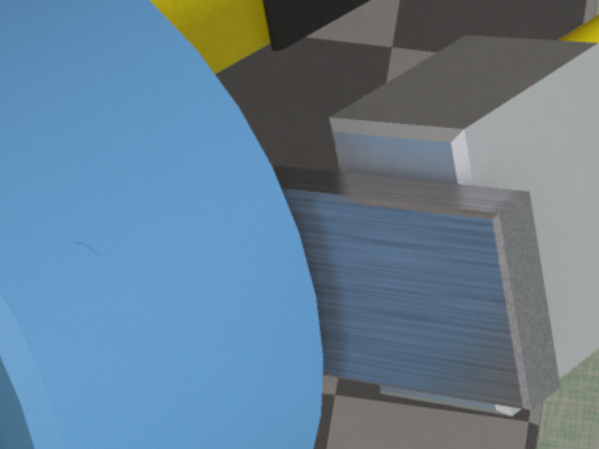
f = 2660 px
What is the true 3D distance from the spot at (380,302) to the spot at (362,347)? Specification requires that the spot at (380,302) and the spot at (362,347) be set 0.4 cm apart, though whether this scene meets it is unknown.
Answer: roughly 0.6 cm
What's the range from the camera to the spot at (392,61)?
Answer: Around 64.7 cm.
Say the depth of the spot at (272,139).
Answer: 64.2 cm from the camera.
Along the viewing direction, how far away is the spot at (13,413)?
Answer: 23 cm or so.
